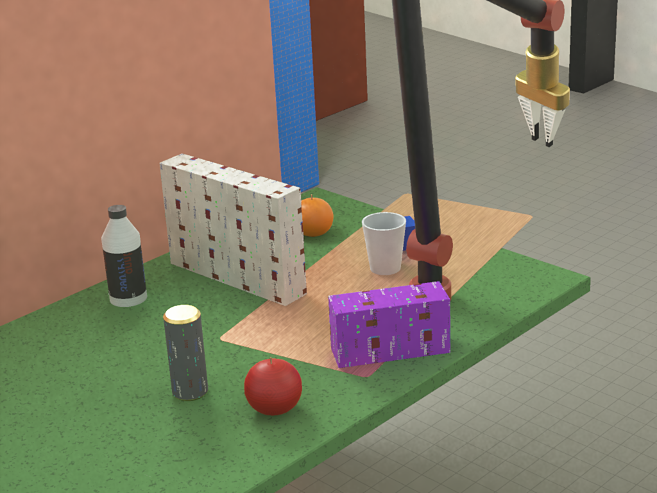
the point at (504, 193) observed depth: 422 centimeters.
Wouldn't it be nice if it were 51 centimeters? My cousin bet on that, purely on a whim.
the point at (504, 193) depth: 422 centimeters.
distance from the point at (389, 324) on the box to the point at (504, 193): 239 centimeters.
